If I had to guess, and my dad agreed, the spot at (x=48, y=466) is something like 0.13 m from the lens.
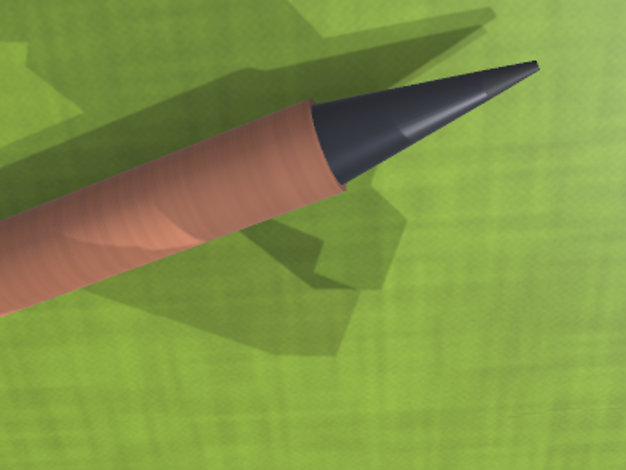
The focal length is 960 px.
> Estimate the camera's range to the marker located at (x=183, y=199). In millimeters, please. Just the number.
117
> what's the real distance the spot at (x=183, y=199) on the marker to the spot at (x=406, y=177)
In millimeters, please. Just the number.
32
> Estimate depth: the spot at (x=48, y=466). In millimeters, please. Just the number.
164
